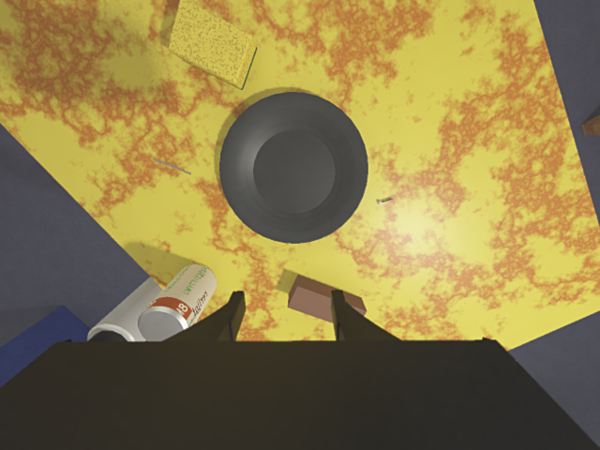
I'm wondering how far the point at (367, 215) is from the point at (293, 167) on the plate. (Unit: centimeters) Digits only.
14.1

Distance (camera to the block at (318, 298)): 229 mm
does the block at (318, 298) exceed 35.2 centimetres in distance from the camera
no

